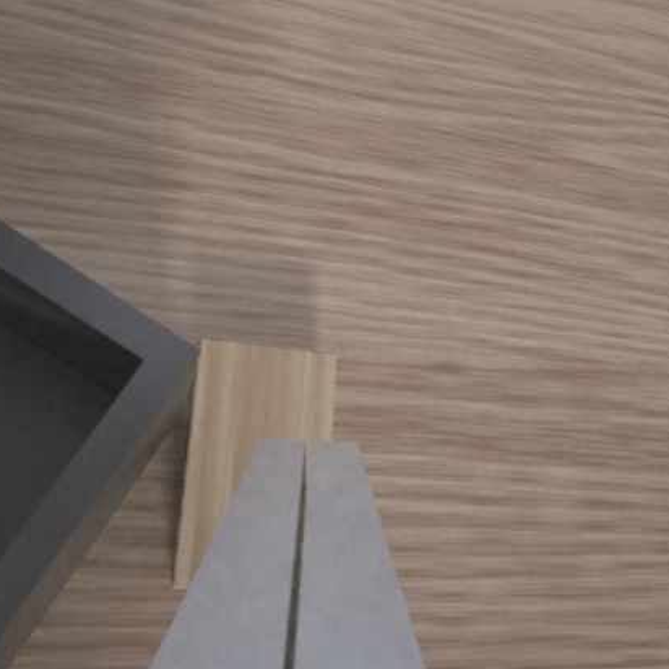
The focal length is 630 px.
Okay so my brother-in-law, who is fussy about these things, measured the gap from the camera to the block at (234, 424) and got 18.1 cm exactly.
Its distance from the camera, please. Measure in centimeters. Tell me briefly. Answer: 18.1 cm, as you mentioned.
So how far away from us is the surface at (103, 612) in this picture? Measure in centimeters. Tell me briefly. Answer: It's 18.2 cm away.
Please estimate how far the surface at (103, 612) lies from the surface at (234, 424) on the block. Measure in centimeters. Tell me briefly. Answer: Straight line: 6.8 cm.
